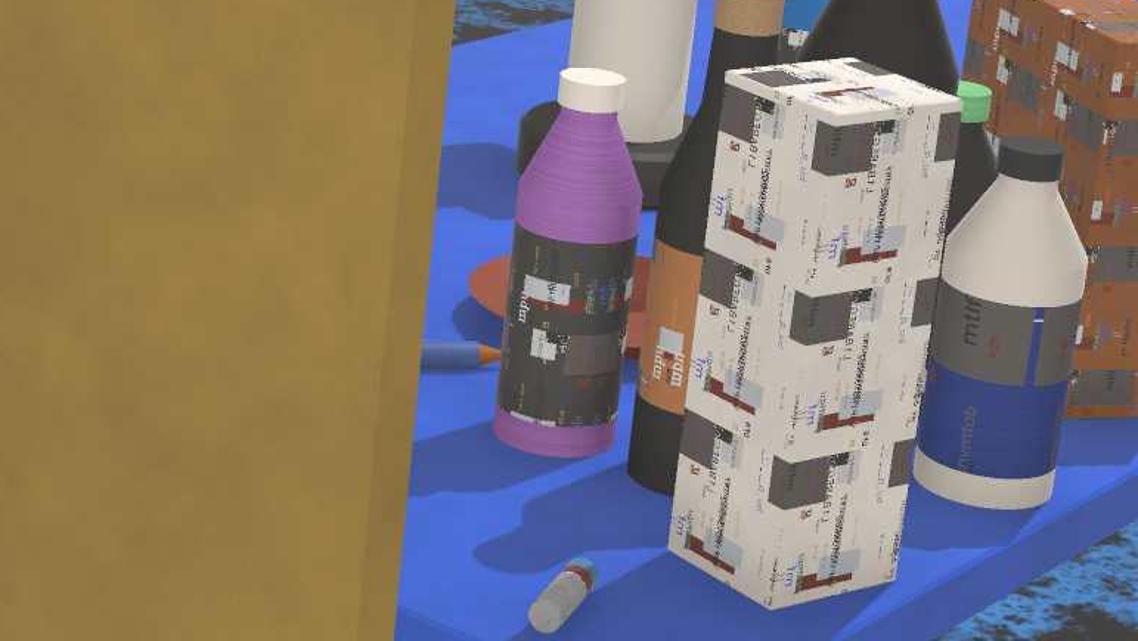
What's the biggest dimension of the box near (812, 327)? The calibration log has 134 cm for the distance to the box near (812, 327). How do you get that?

Depth = 134.0 cm (from the question)
Edges: (781, 607), (848, 57)
Apparent size = √((848 - 781)² + (607 - 57)²) = 554 px
Focal length ≈ 3180 px
True size = depth · apparent size / focal length = 134.0 · 554 / 3180 = 23.3 cm
